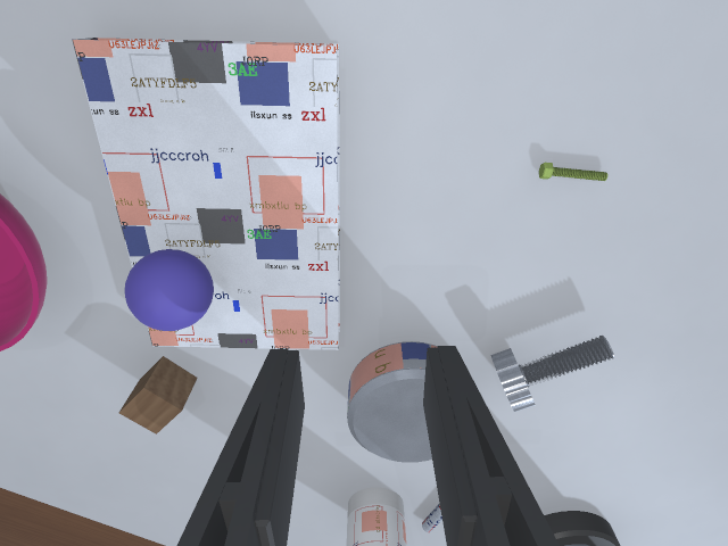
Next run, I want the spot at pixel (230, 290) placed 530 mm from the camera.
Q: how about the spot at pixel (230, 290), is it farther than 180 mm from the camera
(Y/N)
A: Y
